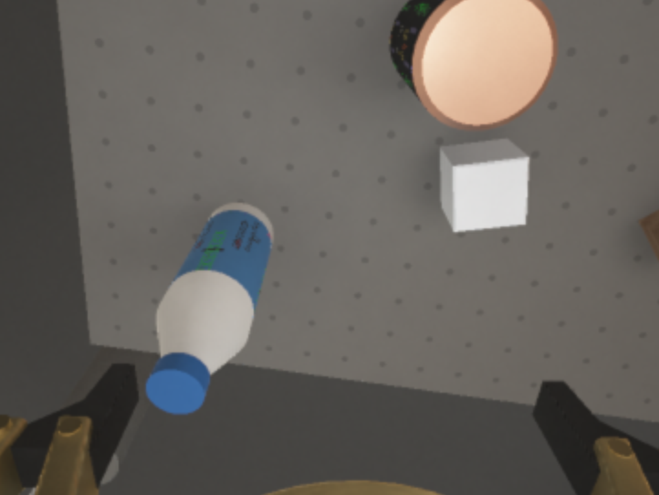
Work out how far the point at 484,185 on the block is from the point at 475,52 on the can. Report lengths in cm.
approx 12.3 cm

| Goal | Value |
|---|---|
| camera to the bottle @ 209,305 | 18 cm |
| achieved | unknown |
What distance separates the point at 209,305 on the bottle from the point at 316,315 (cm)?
Straight line: 18.1 cm.

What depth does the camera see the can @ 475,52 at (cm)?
Around 22.2 cm.

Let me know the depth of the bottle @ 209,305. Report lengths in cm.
Maybe 27.2 cm.

